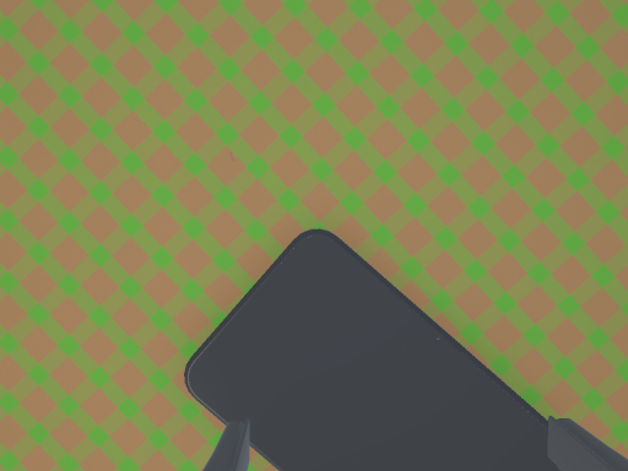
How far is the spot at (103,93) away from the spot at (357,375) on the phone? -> 12.4 centimetres
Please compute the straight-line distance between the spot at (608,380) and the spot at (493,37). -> 11.9 centimetres
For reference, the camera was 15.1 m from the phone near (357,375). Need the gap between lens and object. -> About 15.1 centimetres, going by the photo. Is 15.1 m a typo?
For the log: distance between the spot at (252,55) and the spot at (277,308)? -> 8.2 centimetres
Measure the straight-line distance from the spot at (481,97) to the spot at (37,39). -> 14.6 centimetres
